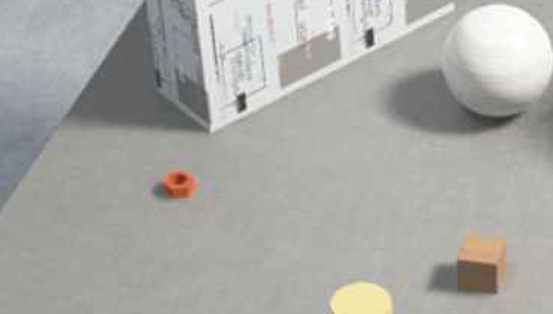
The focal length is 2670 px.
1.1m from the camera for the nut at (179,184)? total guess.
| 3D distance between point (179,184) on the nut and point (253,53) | 0.09m |
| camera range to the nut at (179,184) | 1.59m |
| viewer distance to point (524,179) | 1.57m |
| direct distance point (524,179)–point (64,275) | 0.27m |
